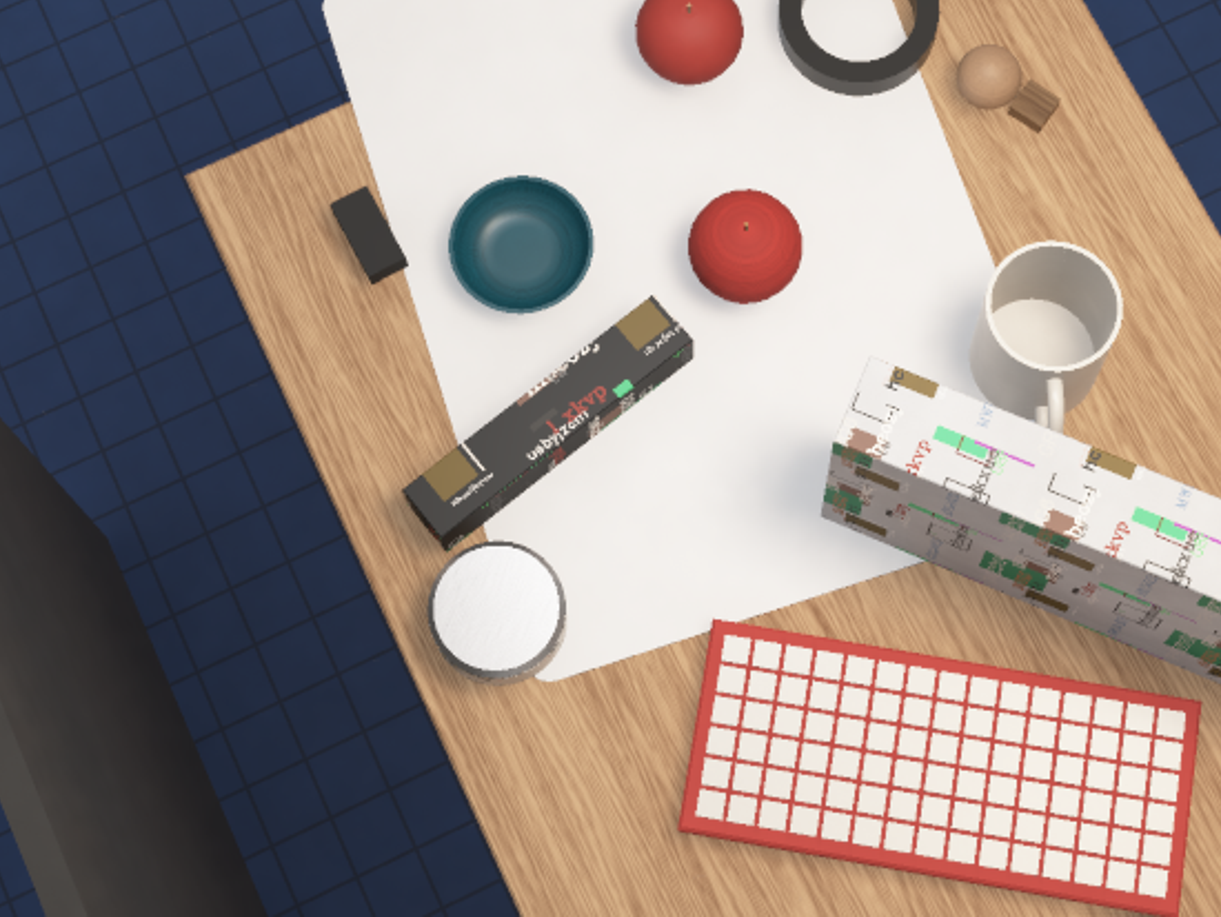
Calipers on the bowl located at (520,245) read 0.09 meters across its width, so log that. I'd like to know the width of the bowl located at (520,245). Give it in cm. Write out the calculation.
Physical size = 9.0 cm (from the question)
There's nothing to calculate: the width is 9.0 cm.
